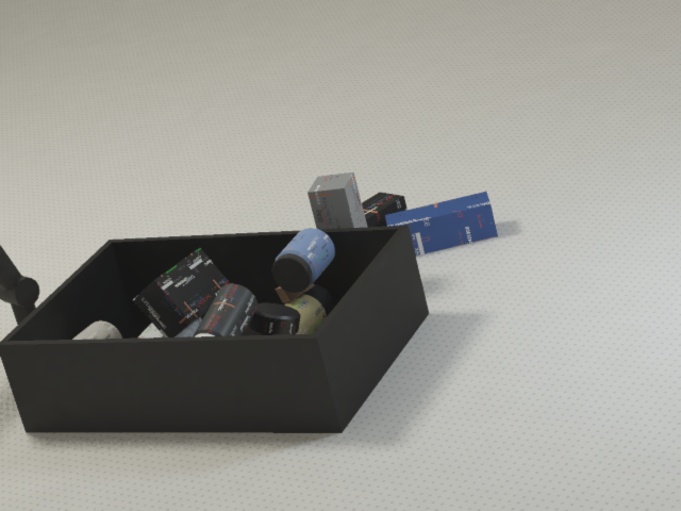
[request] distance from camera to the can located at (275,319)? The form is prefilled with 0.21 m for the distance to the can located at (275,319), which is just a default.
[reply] Close to 3.37 m.
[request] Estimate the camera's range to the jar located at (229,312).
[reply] It's about 3.31 m away.
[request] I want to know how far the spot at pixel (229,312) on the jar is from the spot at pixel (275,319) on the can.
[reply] ~0.09 m
